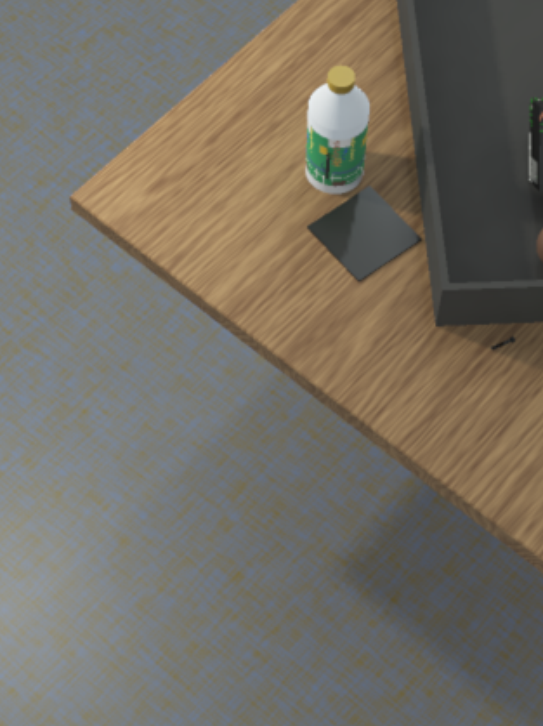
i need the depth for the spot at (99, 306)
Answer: That's 262 cm.
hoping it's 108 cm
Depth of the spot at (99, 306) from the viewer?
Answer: Roughly 262 cm.
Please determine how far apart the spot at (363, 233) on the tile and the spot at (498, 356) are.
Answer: Estimated: 21 cm.
